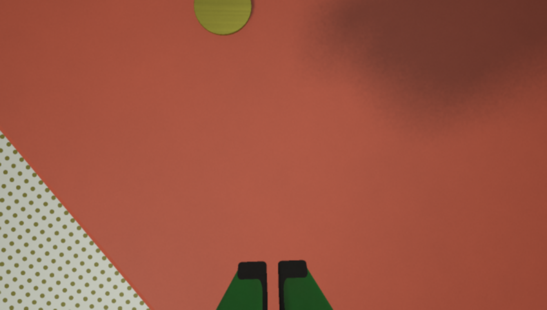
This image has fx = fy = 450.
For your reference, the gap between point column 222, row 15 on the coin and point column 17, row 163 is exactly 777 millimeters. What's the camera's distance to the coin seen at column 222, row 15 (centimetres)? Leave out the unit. 14
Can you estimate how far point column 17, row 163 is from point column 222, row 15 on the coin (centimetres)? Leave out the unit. 77.7
